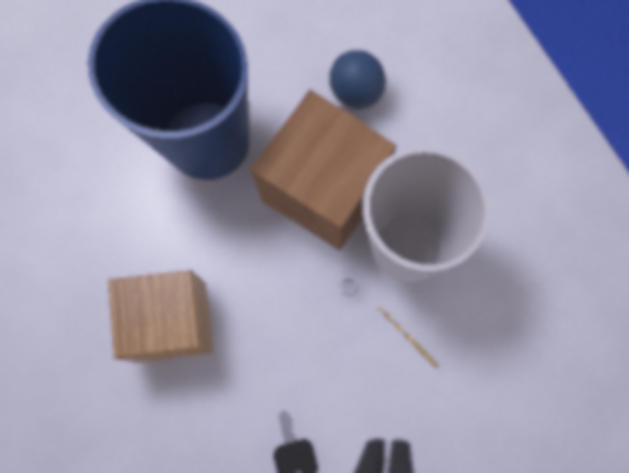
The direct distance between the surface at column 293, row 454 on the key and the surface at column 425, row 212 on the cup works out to 18.2 cm.
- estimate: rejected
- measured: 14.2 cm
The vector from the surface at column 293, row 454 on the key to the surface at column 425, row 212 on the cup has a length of 14.2 cm.
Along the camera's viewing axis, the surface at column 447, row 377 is 32.6 cm out.
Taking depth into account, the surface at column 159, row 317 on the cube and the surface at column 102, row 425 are 6.9 cm apart.
